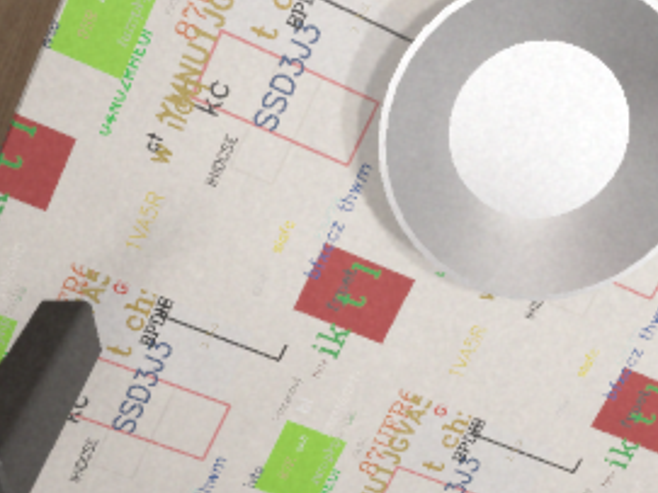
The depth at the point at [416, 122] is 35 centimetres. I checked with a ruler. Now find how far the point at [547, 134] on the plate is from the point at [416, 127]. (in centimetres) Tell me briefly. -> I get 6.3 centimetres.
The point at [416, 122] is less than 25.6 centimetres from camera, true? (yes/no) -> no
